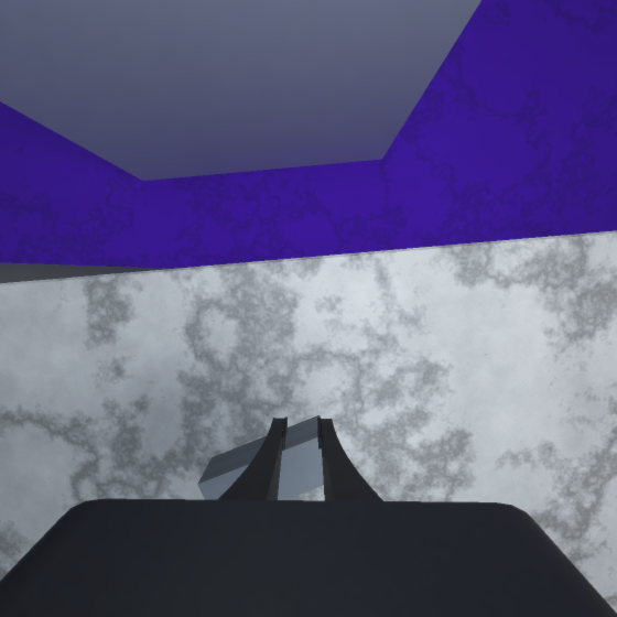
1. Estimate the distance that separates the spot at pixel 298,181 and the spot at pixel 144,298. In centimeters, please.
88.8
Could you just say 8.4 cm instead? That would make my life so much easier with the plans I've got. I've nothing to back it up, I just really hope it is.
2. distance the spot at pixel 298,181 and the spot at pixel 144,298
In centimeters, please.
88.8
